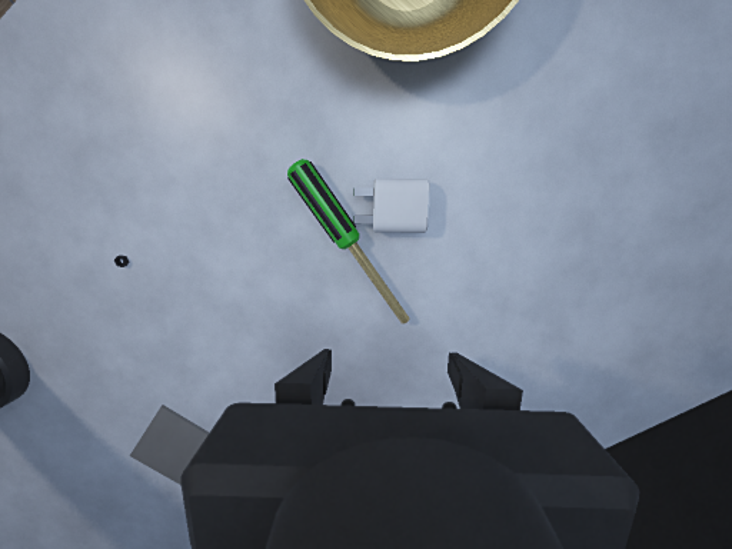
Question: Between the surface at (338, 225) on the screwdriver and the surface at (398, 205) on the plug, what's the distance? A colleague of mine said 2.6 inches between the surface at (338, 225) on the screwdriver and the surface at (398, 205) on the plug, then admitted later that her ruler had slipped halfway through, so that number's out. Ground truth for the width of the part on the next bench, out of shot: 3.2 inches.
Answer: About 2 inches.

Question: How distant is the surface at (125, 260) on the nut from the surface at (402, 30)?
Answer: About 11.8 inches.

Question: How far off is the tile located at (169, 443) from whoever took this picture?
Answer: About 13.7 inches.

